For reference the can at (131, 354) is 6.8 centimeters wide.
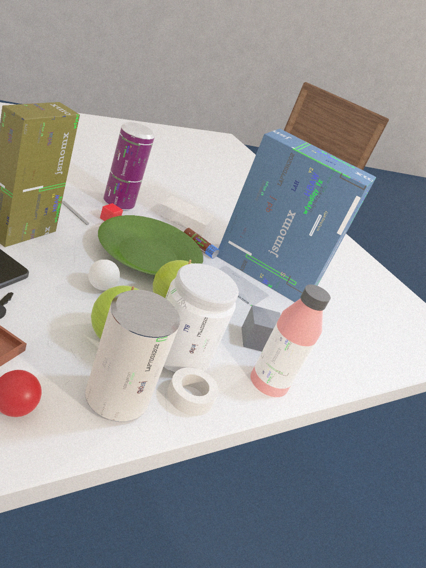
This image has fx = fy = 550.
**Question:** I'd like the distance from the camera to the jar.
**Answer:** ~61 centimeters

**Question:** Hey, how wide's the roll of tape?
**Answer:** ~5.4 centimeters

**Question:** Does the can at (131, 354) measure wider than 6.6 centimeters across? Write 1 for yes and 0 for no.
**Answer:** 1

